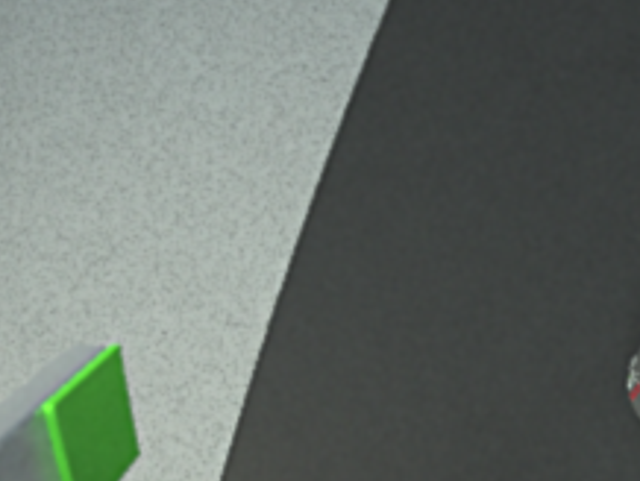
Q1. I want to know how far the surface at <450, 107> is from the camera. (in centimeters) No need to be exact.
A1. approx. 48 centimeters

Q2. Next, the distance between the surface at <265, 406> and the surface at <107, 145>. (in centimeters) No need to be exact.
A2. approx. 127 centimeters

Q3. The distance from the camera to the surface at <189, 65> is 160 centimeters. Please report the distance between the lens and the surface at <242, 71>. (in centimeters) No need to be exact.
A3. approx. 157 centimeters

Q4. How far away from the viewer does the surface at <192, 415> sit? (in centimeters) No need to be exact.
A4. approx. 112 centimeters

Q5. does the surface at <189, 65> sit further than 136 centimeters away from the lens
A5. yes

